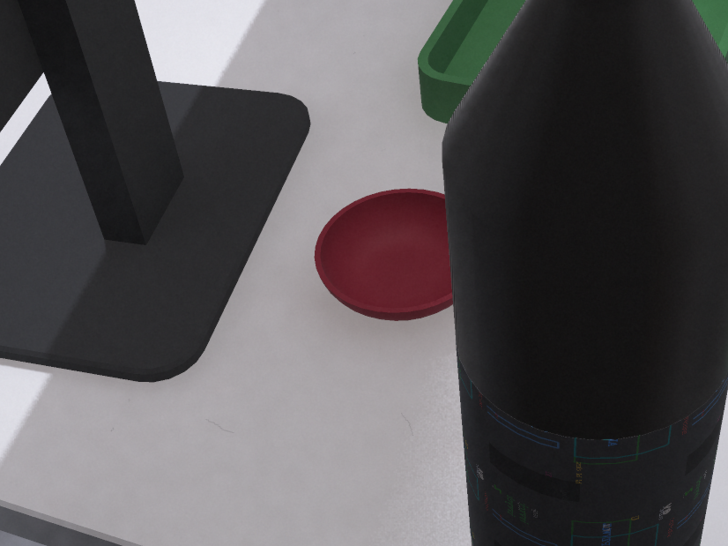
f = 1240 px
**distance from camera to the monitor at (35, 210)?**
about 68.8 cm

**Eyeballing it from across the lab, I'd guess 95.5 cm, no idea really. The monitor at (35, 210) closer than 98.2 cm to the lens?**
yep

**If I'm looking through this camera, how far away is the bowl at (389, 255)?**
about 64.3 cm

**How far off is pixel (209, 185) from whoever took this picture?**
about 68.7 cm

